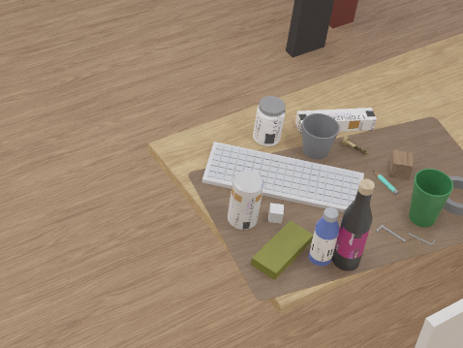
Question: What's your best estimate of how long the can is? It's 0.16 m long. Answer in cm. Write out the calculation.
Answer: Physical span: about 16.0 cm (from the question)
Answer: 16.0 cm
